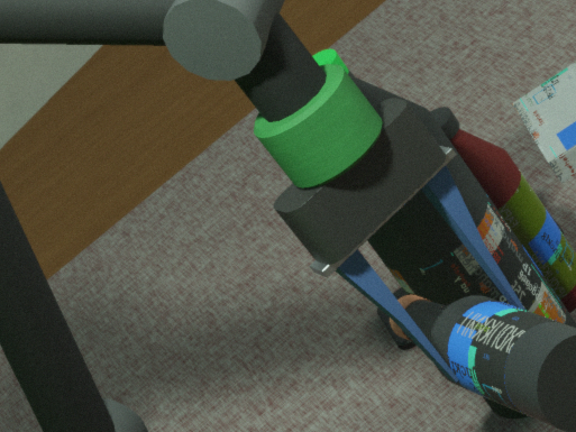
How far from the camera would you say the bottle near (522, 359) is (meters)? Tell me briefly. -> Close to 1.4 m.
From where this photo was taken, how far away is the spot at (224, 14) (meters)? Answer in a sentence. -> That's 1.36 m.
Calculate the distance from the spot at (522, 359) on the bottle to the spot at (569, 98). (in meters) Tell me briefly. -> Around 0.61 m.
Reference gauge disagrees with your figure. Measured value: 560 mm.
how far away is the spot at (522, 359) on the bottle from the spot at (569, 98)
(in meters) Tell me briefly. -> 0.56 m
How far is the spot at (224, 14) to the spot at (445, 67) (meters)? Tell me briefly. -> 0.78 m
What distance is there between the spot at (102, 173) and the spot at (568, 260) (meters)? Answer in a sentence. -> I get 2.37 m.
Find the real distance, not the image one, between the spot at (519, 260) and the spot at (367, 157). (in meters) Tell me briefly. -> Straight line: 0.26 m.
